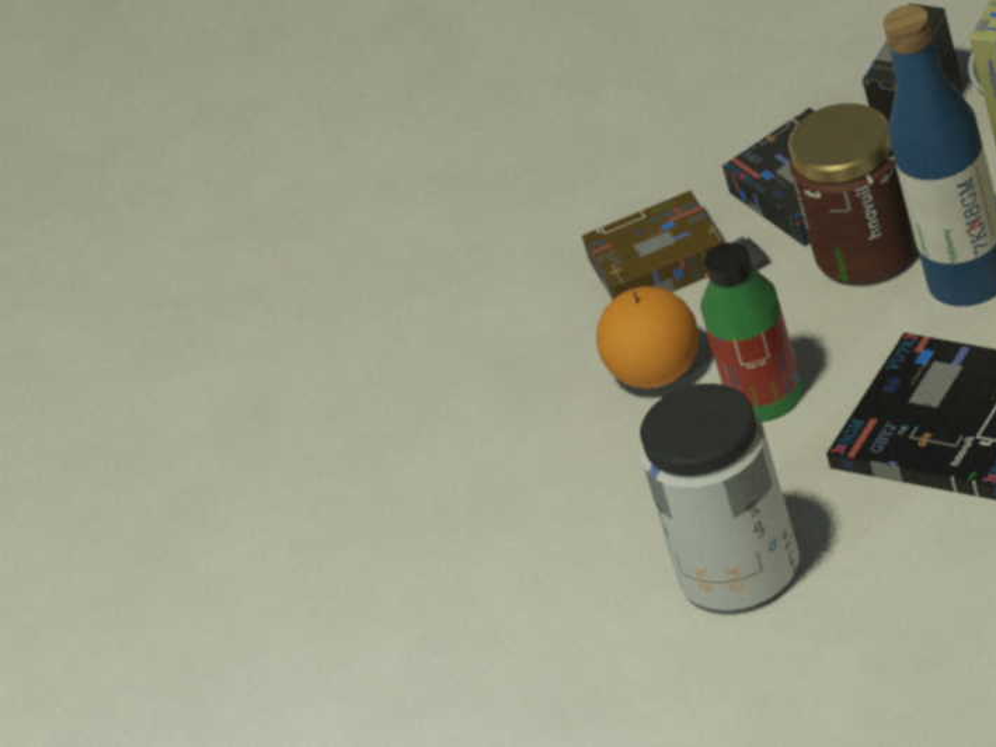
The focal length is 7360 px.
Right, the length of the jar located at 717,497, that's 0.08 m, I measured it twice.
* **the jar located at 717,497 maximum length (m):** 0.08
